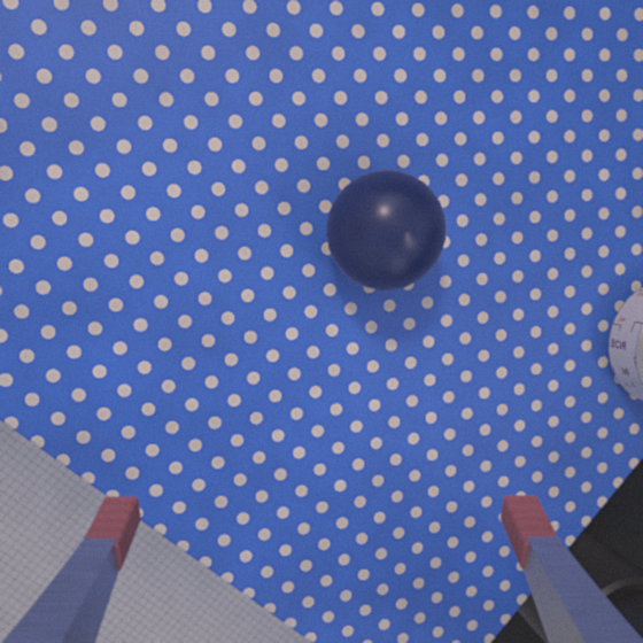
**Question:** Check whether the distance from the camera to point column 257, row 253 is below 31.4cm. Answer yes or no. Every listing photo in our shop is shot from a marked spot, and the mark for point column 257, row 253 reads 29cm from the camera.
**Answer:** yes

